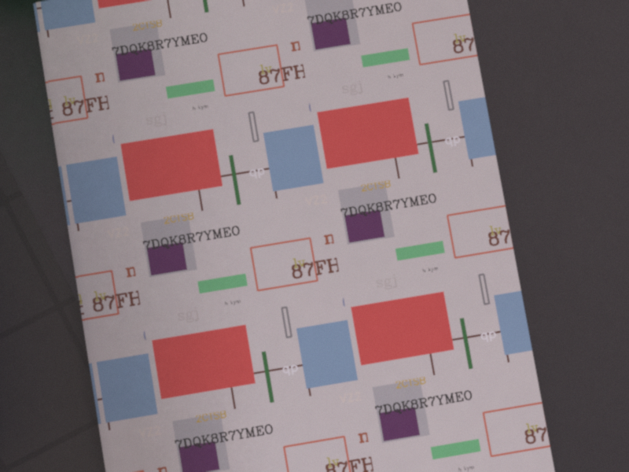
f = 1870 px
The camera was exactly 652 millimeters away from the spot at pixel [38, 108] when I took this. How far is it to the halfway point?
326 millimeters

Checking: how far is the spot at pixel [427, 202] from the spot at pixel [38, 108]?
about 139 millimeters

